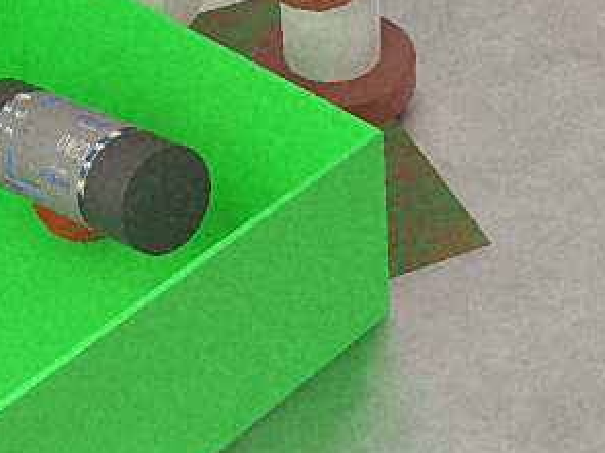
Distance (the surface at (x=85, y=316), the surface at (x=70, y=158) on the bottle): 176 millimetres
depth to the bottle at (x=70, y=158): 1201 millimetres
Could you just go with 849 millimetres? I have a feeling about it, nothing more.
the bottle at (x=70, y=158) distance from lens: 1201 millimetres
